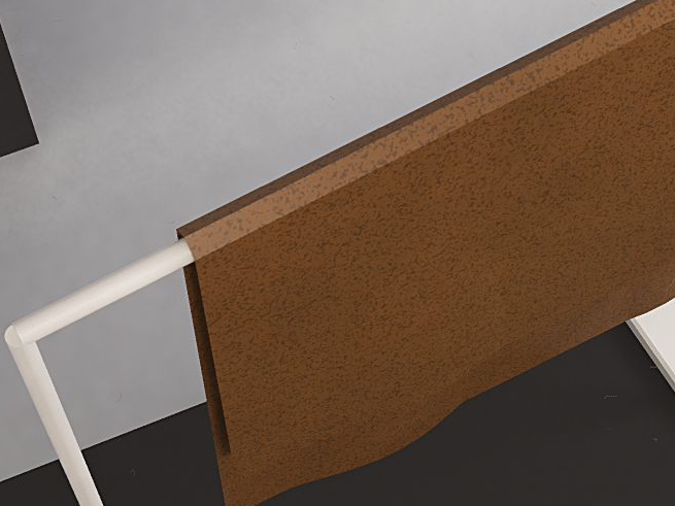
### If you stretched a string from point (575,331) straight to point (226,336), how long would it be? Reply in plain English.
Close to 26.7cm.

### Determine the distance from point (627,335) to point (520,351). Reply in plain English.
24.4cm or so.

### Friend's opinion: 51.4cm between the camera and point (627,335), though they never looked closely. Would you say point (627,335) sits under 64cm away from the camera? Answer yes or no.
no

